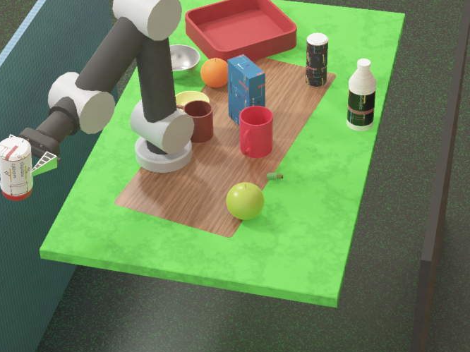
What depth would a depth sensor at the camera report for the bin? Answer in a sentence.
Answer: In camera coordinates, the bin has a depth of 3.22 metres.
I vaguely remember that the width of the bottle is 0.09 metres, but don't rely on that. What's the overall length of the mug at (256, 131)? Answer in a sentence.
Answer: The true length of the mug at (256, 131), not its pixel size, is 0.12 metres.
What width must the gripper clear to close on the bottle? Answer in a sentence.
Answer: Measured across, the bottle comes to 0.06 metres.
